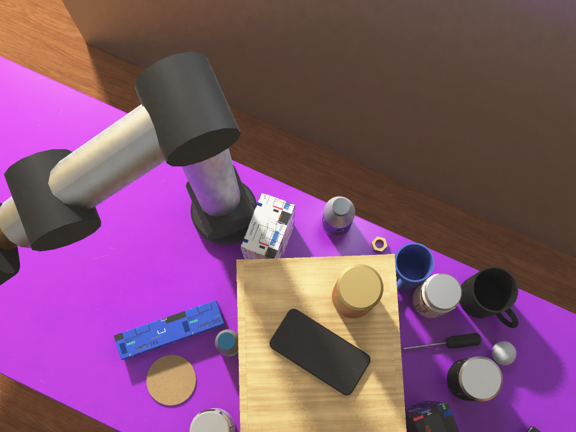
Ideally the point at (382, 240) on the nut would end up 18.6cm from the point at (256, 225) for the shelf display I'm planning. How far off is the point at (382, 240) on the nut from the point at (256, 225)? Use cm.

27.7cm

